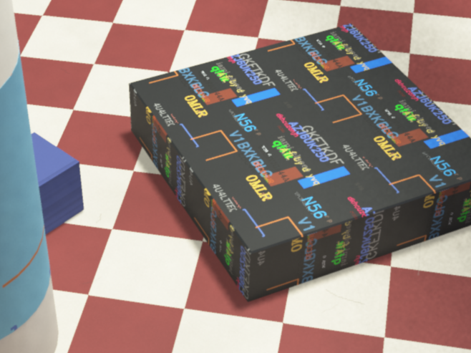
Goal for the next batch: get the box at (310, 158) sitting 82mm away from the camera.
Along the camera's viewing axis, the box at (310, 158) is 526mm out.
